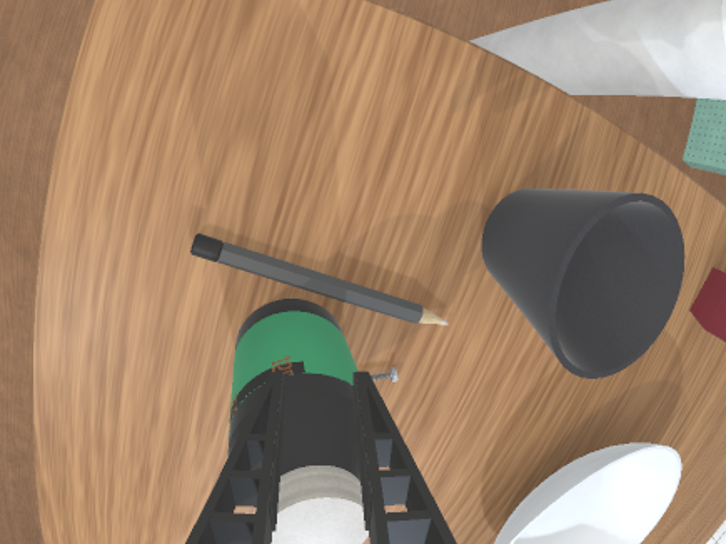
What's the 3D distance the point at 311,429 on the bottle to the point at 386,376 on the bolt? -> About 4.1 inches
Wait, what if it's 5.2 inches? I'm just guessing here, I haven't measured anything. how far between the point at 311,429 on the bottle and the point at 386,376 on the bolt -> About 4.1 inches
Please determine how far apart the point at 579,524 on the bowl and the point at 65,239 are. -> About 17.1 inches
